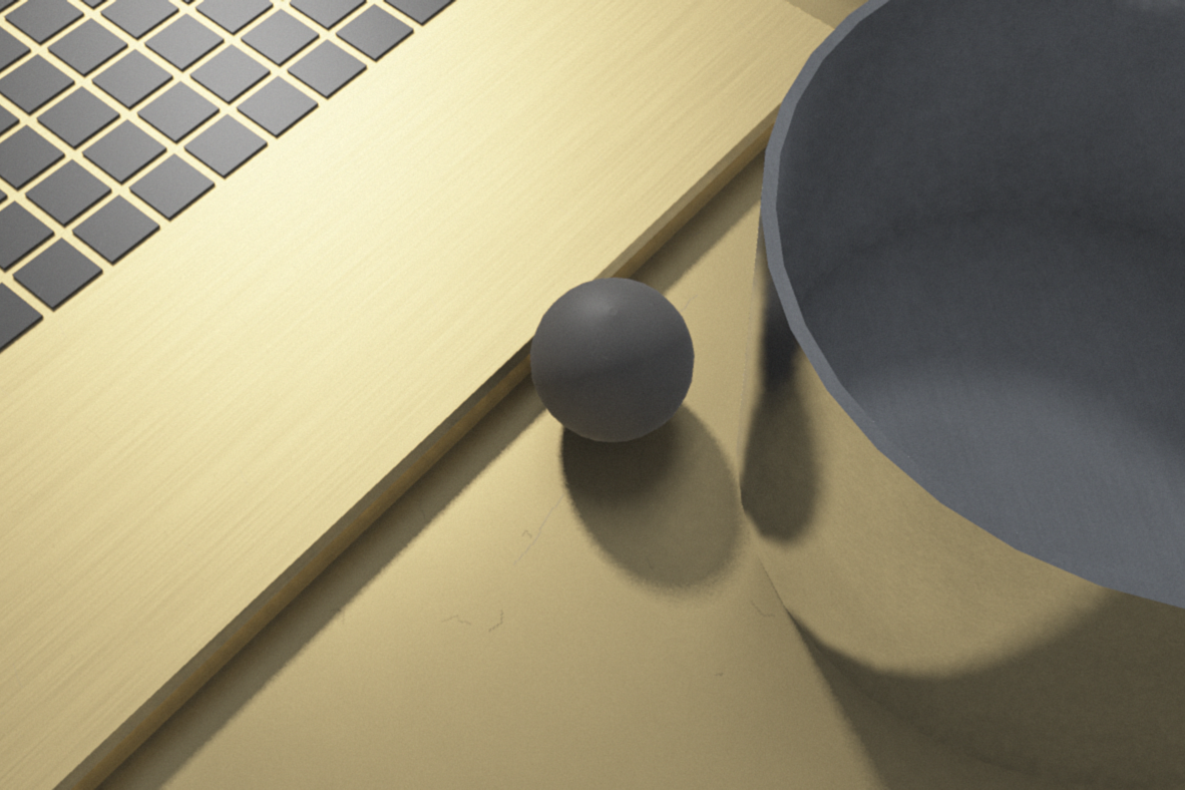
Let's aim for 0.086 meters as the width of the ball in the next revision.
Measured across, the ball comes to 0.039 meters.
